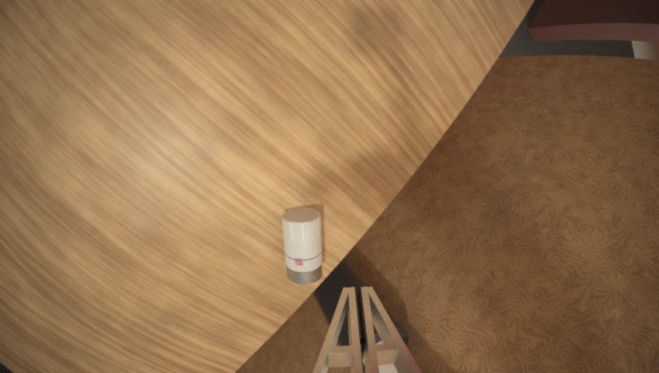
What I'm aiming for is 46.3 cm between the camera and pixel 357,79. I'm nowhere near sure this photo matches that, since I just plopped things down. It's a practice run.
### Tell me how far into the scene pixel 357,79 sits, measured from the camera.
23.5 cm.

